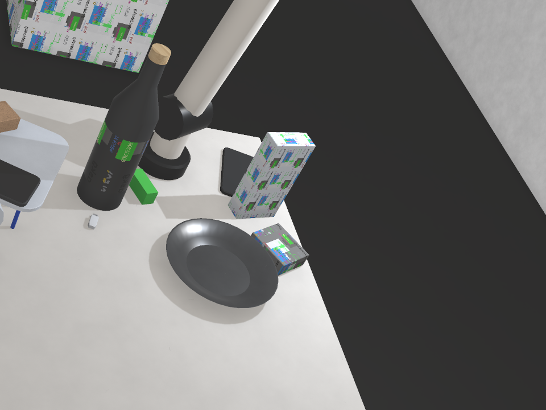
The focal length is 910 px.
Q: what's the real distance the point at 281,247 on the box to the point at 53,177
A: 0.41 metres
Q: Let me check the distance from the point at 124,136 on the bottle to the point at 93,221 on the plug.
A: 0.15 metres
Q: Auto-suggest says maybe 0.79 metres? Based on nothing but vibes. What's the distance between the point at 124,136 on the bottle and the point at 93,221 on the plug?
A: The distance is about 0.15 metres.
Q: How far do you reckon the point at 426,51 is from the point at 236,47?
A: Somewhere around 3.58 metres.
